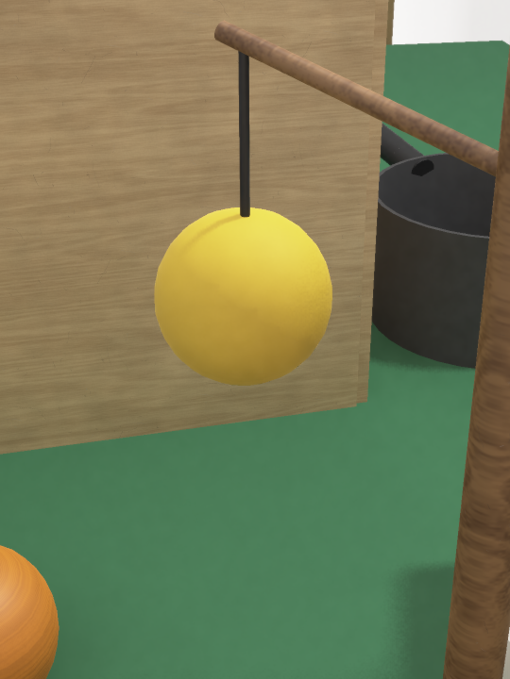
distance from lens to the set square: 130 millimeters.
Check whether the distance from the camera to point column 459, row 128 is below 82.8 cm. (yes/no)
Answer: no
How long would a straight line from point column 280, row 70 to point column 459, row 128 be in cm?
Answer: about 91 cm
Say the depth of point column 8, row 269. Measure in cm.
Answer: about 55.4 cm
